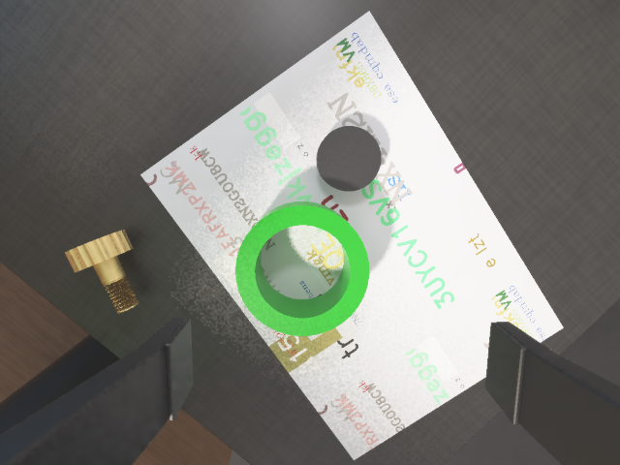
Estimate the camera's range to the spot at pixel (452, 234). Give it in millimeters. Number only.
362

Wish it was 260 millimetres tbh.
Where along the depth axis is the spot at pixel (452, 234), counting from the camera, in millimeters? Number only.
362

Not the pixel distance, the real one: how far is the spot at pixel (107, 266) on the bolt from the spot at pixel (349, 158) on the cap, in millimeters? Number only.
220

